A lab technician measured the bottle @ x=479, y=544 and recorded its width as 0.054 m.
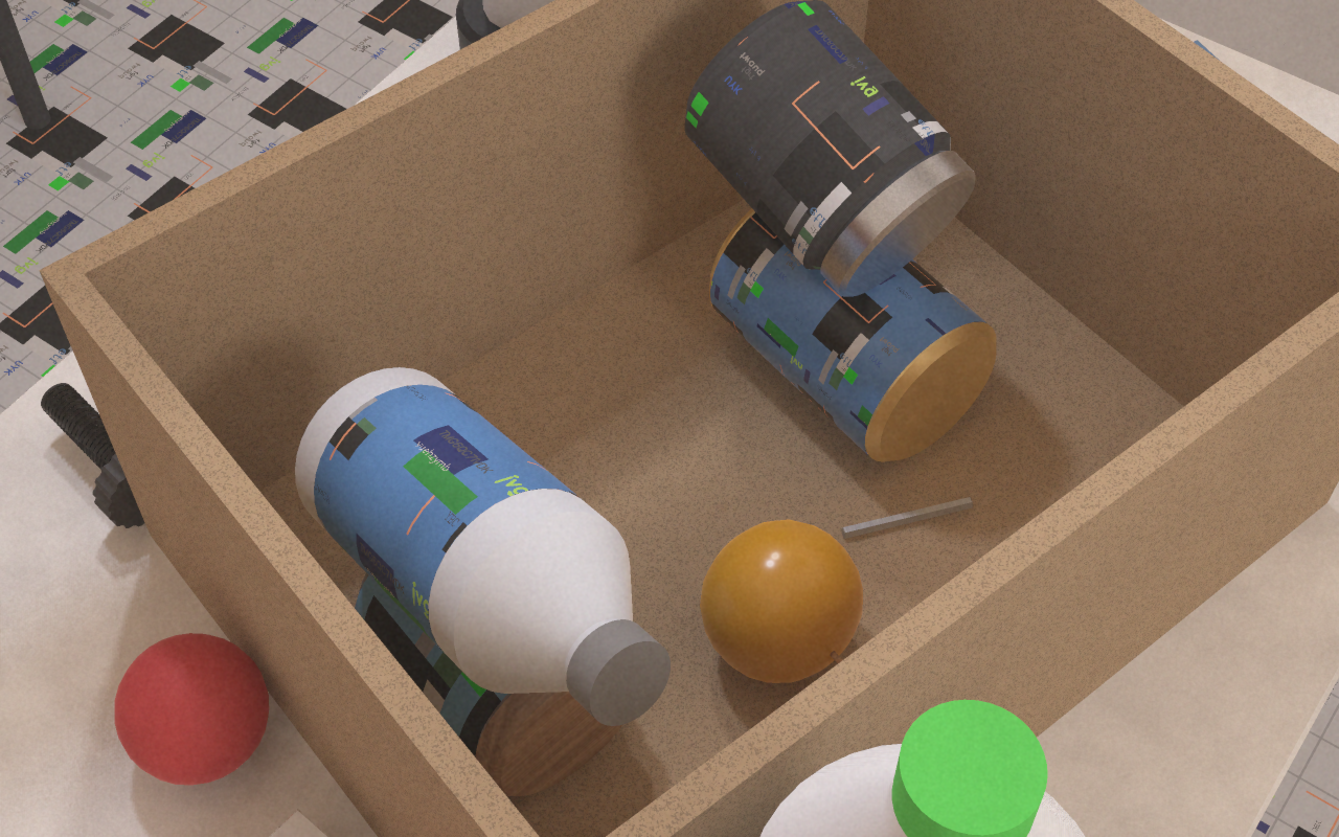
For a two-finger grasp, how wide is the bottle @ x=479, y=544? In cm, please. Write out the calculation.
Real size: about 5.4 cm, as given
No estimate is needed, so the answer is 5.4 cm.
